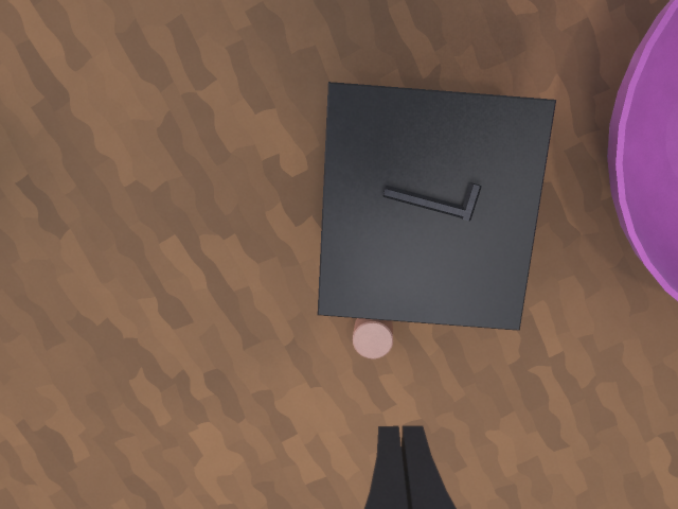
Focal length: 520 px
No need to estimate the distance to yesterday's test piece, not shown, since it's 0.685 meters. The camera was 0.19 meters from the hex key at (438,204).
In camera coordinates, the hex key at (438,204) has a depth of 0.19 meters.
